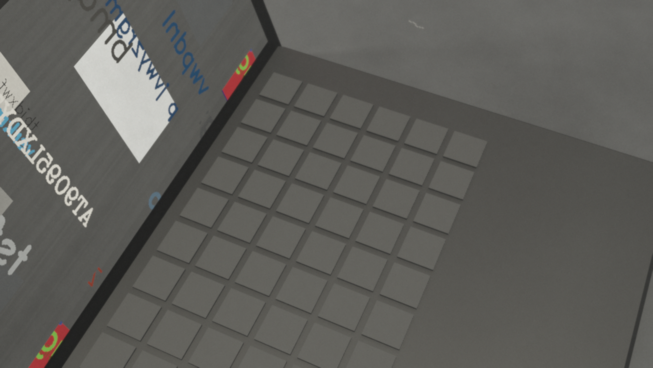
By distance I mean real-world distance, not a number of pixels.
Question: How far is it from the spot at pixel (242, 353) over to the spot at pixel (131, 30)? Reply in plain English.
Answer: Straight-line distance, the spot at pixel (242, 353) to the spot at pixel (131, 30): 13.4 cm.

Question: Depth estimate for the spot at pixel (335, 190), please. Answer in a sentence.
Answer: Relative to the camera, the spot at pixel (335, 190) sits at a depth of 33.9 cm.

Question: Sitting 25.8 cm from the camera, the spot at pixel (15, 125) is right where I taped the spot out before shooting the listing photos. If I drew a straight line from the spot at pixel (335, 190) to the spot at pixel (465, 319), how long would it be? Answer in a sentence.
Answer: Measured point to point, the spot at pixel (335, 190) and the spot at pixel (465, 319) are 8.1 cm apart.

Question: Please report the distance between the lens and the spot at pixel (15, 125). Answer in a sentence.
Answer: The range from the camera to the spot at pixel (15, 125) is 25.8 cm.

